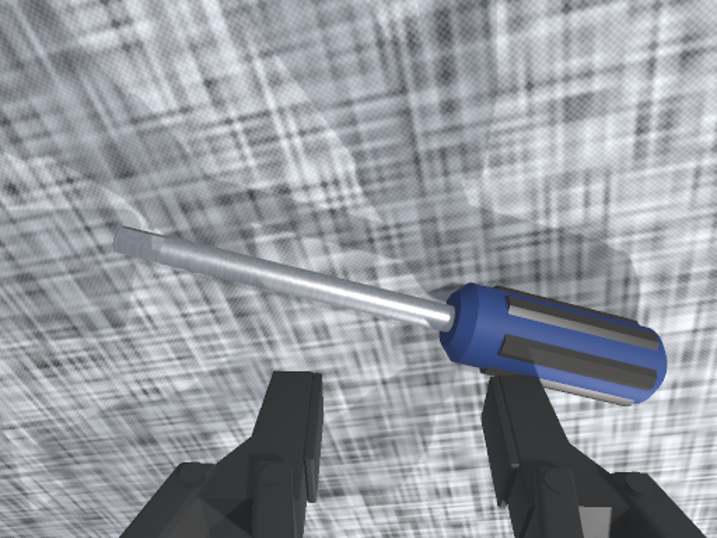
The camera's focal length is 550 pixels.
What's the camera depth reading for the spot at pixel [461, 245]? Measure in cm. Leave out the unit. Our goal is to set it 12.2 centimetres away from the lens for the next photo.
12.9

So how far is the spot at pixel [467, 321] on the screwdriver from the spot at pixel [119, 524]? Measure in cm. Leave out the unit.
17.7

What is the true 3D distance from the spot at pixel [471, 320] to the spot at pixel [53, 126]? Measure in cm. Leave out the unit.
9.8

